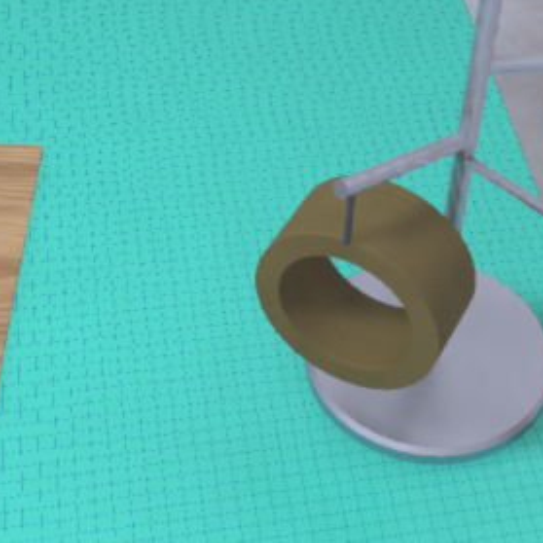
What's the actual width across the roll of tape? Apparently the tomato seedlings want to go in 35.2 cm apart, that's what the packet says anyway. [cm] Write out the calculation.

Distance from the camera ≈ 73.6 cm
Opposite edges: (280, 230), (452, 330)
Size in the image = √((452 − 280)² + (330 − 230)²) = 199 px
Focal length ≈ 1490 px
Physical size = distance from the camera × size in the image / focal length = 73.6 × 199 / 1490 = 9.8 cm
